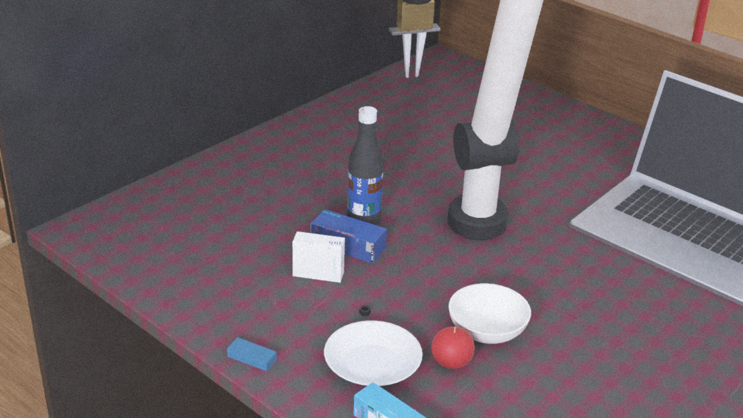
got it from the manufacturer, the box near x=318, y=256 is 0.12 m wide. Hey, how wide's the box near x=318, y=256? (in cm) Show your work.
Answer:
Real size ≈ 12.0 cm (your figure)
So the width is 12.0 cm.
